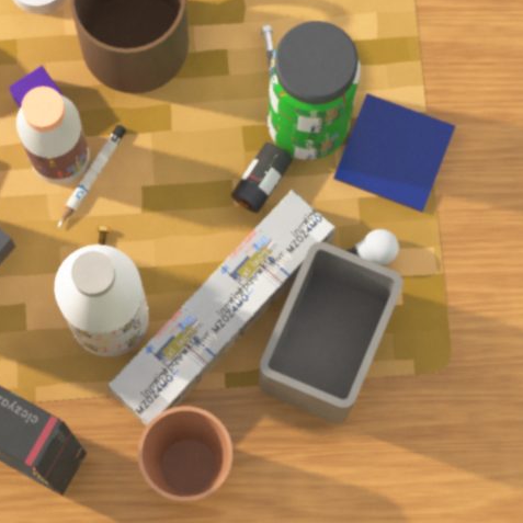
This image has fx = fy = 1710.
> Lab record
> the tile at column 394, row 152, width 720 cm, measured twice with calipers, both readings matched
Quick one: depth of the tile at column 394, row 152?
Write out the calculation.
720 cm can't be right, so I'll go by the picture.
Real size ≈ 7.4 cm
Opposite edges: (350, 135), (439, 169)
Size in pixels = √((439 − 350)² + (169 − 135)²) = 95 px
Distance = focal length × real size / size in pixels = 1710 × 7.4 / 95 = 133.2 cm
